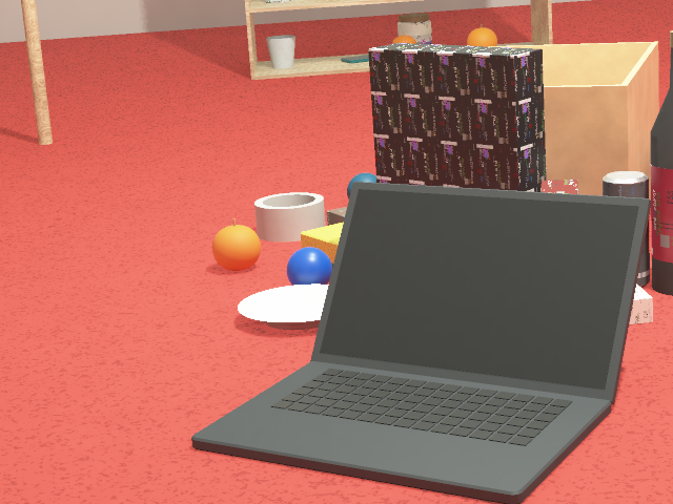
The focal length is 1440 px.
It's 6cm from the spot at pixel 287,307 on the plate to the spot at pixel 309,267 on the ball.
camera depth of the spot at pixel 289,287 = 168cm
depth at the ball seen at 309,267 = 168cm
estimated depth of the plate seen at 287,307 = 165cm
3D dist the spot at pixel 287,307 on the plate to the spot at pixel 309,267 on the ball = 6cm
